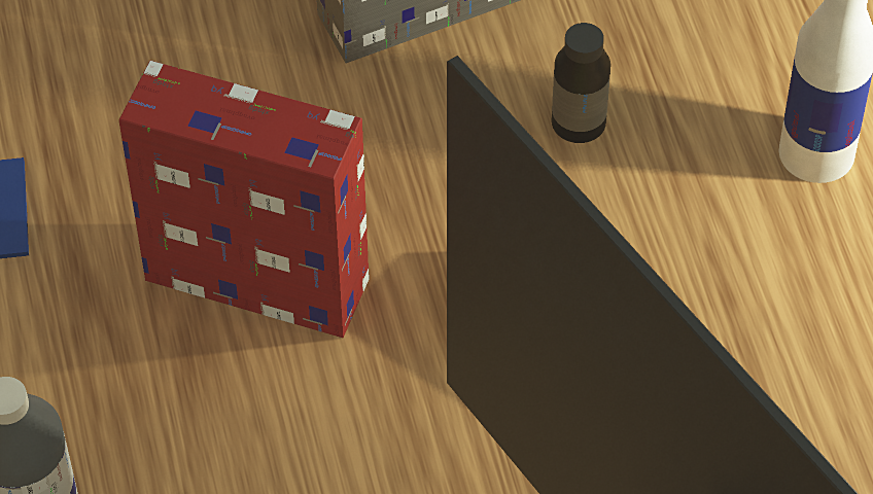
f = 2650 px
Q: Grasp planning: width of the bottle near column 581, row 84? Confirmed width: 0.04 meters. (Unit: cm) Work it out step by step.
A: Physical size = 4.0 cm (your figure)
So the width is 4.0 cm.
